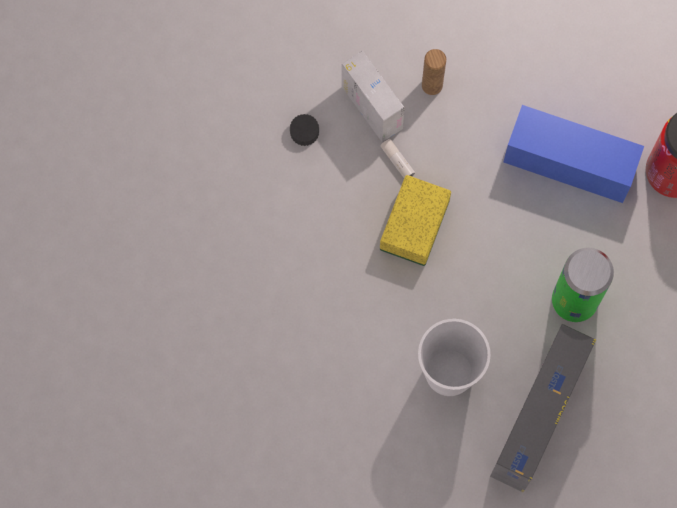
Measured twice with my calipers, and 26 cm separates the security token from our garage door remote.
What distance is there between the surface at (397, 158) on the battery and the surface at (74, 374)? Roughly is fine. Going straight from the surface at (397, 158) on the battery to the surface at (74, 374) covers 44 cm.
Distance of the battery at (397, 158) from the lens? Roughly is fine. In camera coordinates, the battery at (397, 158) has a depth of 217 cm.
